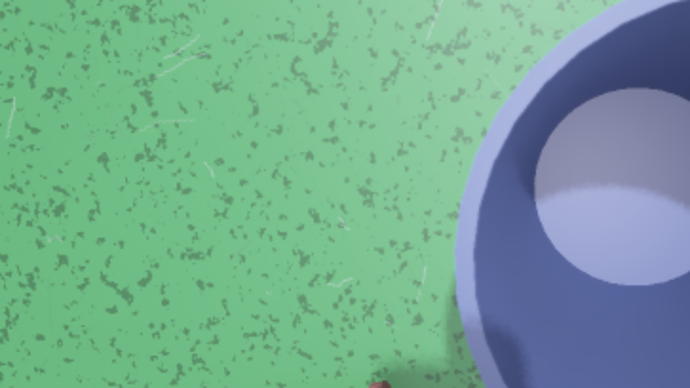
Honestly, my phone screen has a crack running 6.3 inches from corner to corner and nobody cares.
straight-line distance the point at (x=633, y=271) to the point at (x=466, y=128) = 2.5 inches
